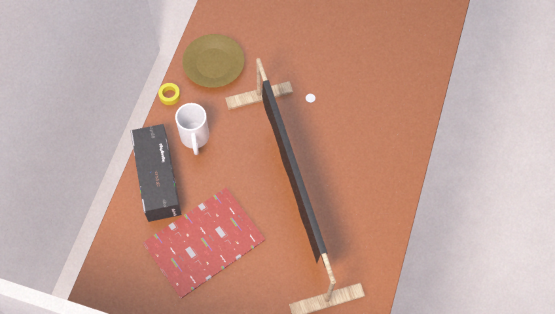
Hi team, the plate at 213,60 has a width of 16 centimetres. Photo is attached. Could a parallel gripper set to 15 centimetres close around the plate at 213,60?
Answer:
No.
